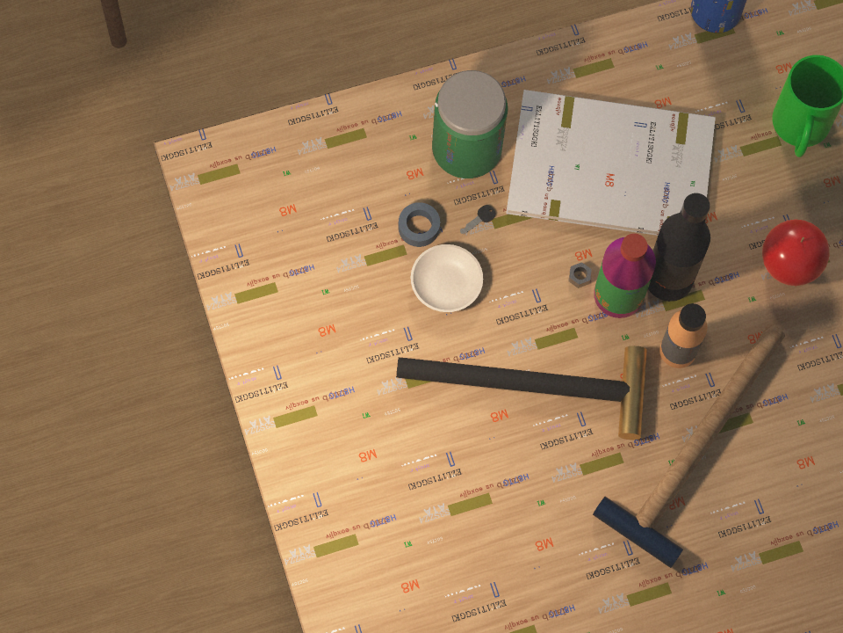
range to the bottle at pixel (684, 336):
246 cm
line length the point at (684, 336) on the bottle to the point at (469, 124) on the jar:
36 cm
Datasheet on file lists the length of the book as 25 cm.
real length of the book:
25 cm
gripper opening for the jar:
9 cm
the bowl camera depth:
265 cm
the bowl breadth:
9 cm
